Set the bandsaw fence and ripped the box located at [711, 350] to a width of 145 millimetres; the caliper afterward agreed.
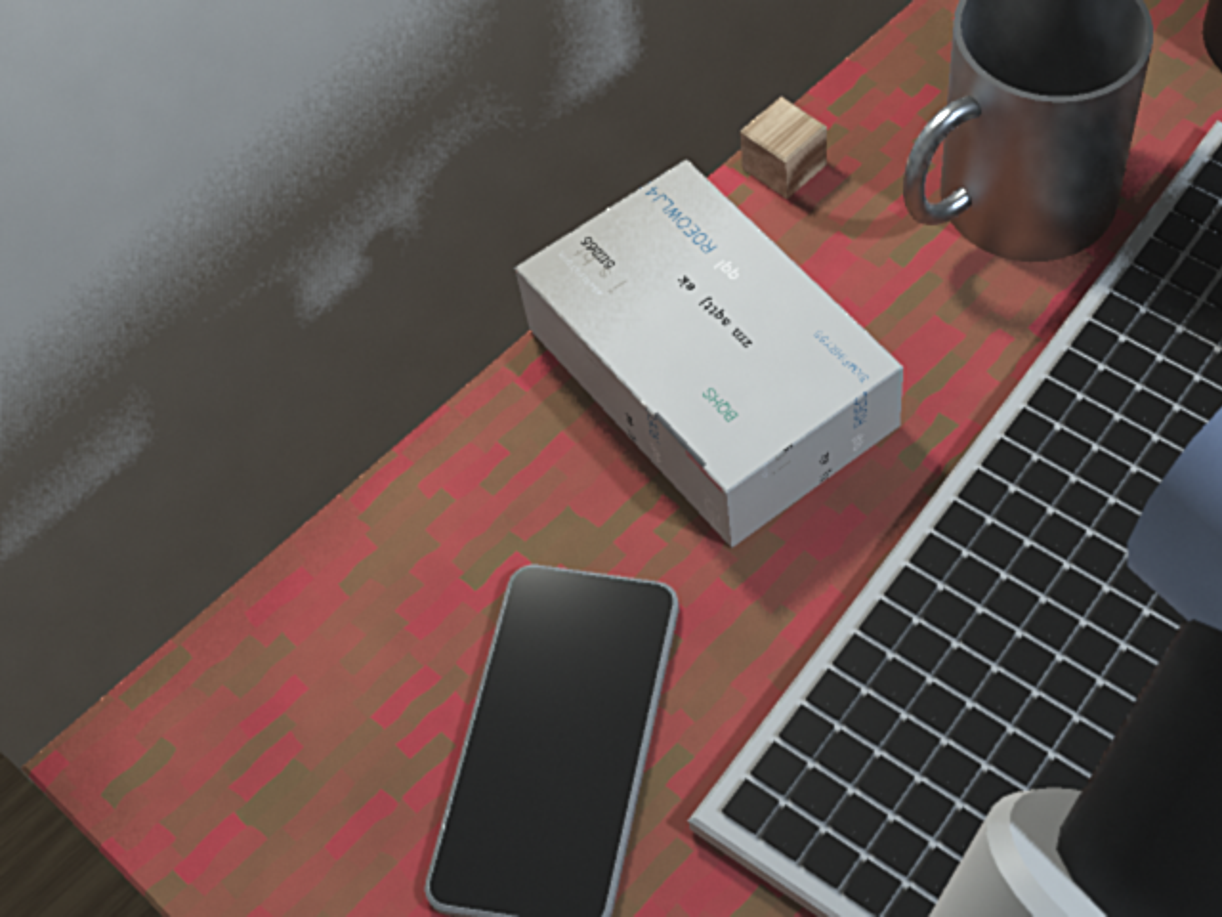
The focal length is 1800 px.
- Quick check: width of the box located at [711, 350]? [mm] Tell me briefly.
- 145 millimetres, going by the figure you gave.
